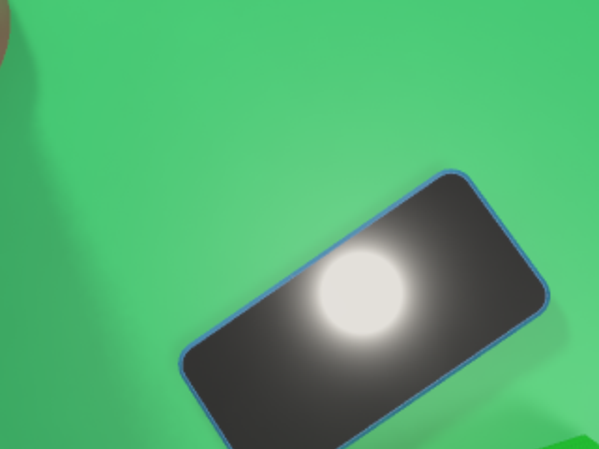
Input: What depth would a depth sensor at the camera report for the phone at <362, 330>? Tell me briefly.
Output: I'd say 401 mm.
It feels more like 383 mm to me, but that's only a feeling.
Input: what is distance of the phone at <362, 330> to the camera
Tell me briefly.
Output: 401 mm from the camera.
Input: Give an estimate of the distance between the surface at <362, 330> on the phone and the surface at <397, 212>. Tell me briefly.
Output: Around 49 mm, point to point.
